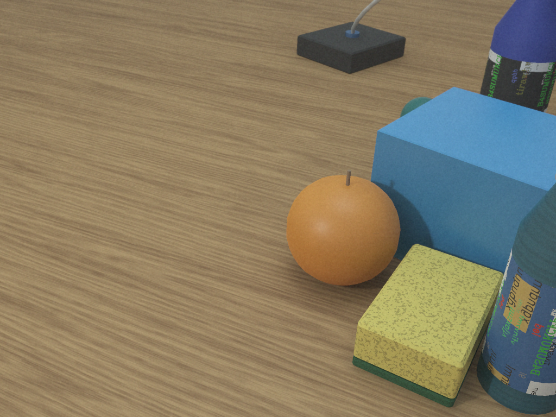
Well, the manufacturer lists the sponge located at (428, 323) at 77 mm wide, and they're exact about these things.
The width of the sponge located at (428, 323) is 77 mm.
